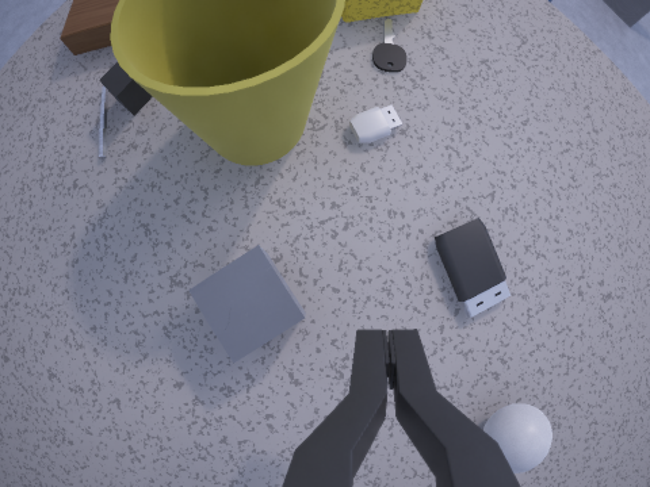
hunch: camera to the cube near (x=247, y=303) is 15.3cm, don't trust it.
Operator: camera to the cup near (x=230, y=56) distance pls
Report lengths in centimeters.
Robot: Depth: 19.1cm.
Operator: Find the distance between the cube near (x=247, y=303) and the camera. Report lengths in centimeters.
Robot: Maybe 16.4cm.
